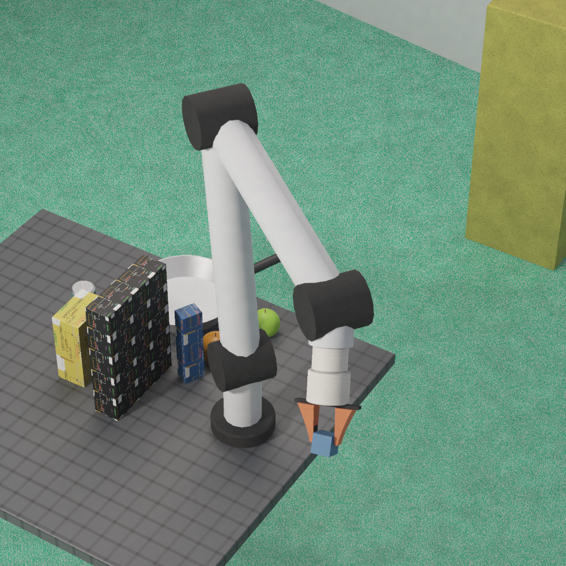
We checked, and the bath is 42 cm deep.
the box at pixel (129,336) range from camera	329 cm
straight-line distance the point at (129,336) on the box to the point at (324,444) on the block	60 cm
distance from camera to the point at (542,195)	473 cm
